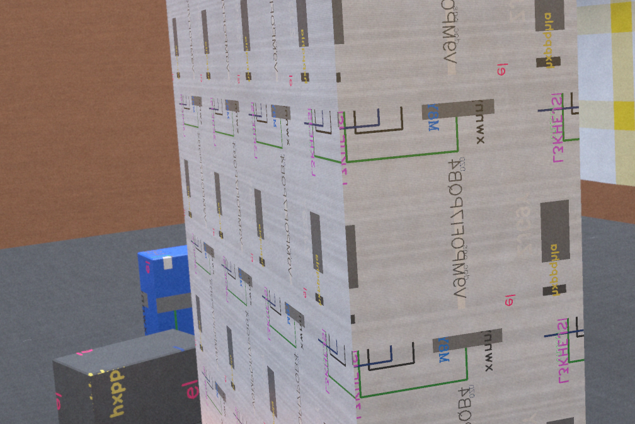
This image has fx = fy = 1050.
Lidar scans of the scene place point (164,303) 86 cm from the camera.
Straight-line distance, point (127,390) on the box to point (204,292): 22 cm.
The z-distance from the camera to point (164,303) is 86 cm.
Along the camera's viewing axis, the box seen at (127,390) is 68 cm out.
